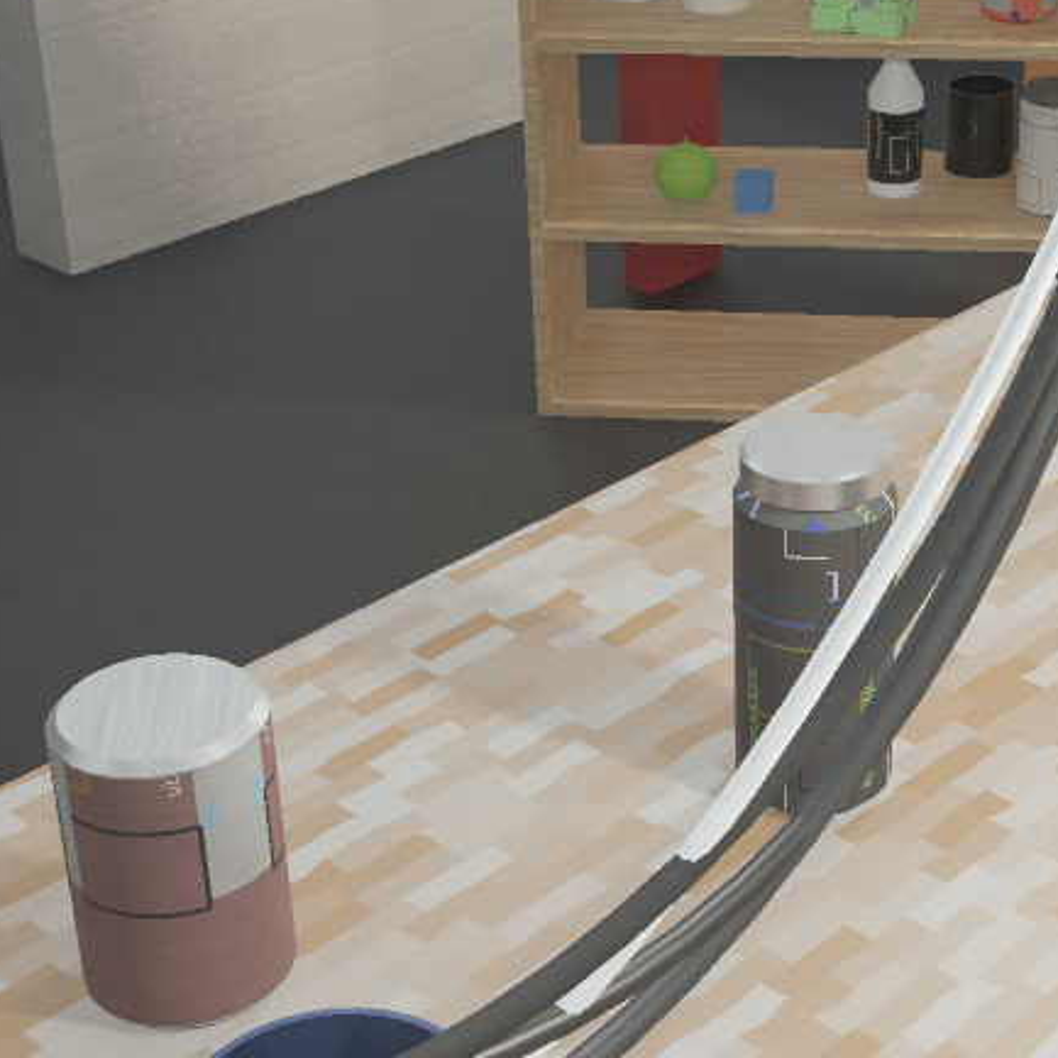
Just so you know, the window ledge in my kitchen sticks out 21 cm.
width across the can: 7.2 cm
